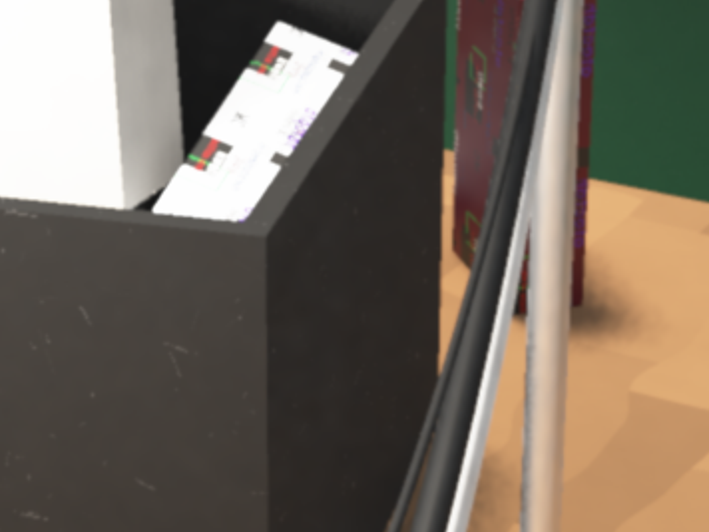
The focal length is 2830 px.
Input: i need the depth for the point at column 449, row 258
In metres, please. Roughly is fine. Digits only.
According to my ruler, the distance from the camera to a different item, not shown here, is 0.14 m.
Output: 1.47
